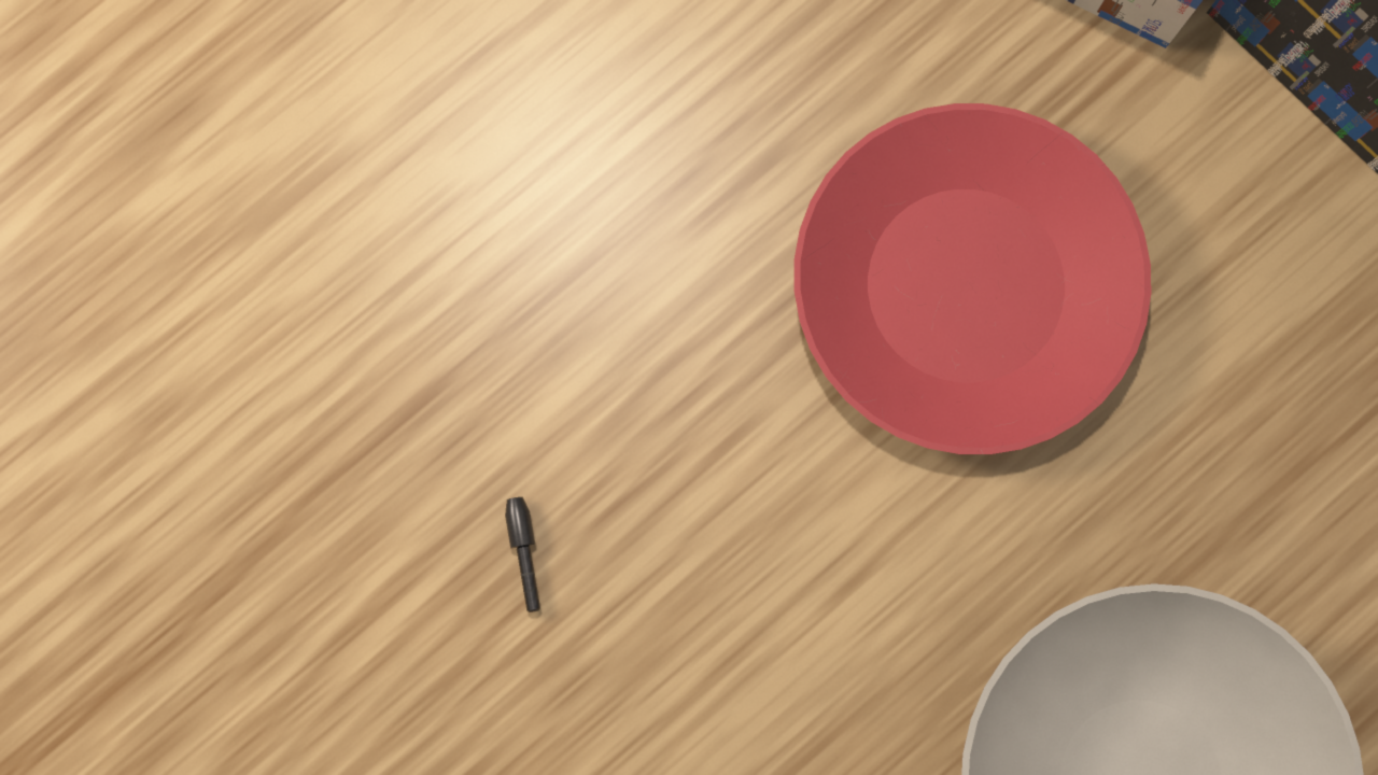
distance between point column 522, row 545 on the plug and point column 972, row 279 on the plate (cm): 23.9
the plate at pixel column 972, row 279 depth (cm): 92.6
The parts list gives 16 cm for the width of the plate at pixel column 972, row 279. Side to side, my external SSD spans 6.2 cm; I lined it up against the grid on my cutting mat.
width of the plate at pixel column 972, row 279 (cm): 16
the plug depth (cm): 89.9
